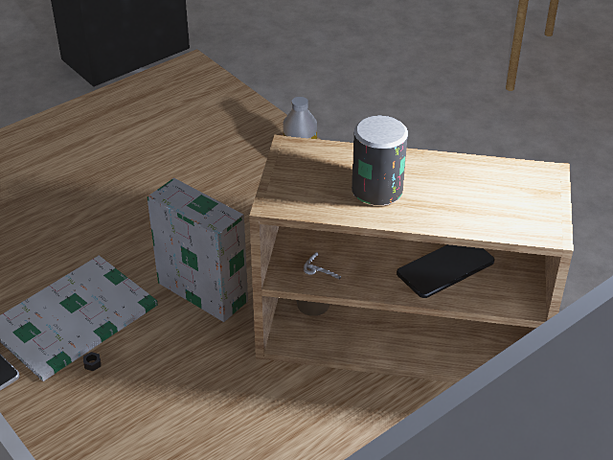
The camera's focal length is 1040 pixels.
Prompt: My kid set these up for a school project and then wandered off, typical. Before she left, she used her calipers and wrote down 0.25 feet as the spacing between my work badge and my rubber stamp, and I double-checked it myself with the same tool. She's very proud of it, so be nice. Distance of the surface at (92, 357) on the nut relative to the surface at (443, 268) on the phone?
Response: 1.9 feet.

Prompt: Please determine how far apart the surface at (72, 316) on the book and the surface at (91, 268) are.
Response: 0.4 feet.

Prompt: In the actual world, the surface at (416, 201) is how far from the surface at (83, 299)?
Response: 2 feet.

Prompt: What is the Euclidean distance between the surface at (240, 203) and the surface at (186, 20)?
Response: 5.4 feet.

